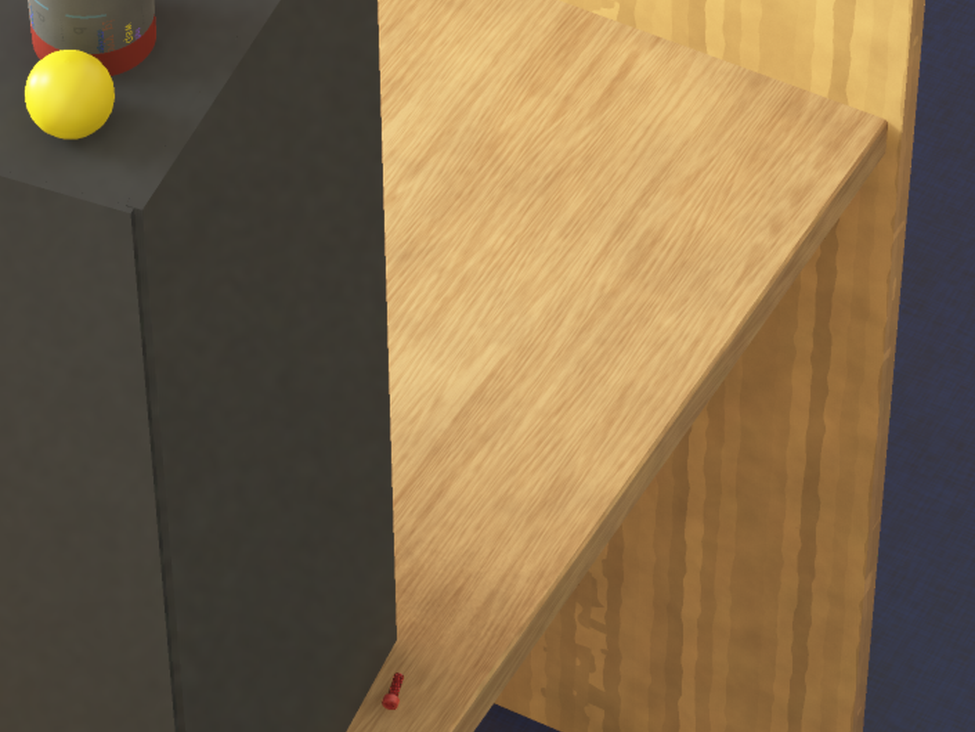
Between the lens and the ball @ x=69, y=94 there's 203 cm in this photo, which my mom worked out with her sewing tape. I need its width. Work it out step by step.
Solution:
Depth ≈ 203.0 cm (from the question)
Edges: (38, 62), (100, 125)
Apparent size = sqrt((100 - 38)^2 + (125 - 62)^2) = 88 px
Focal length ≈ 4570 px
Real size = depth * apparent size / focal length = 203.0 * 88 / 4570 = 3.9 cm
